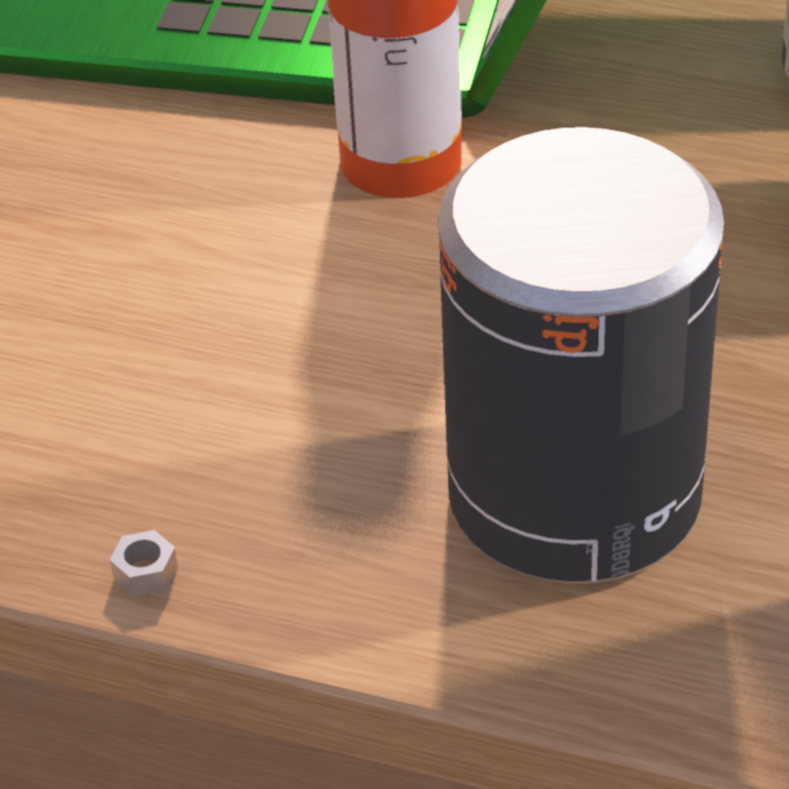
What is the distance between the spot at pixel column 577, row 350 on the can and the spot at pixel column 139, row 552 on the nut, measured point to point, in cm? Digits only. 15.3
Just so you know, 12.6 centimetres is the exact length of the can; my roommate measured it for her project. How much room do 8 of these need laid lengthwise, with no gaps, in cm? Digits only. 100.8
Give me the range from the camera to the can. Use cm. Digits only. 56.3
